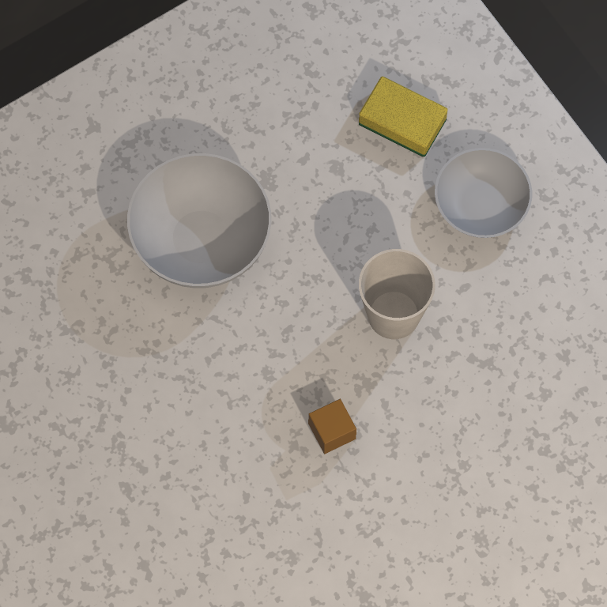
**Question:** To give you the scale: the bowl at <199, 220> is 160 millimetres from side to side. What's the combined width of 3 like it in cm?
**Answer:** 48

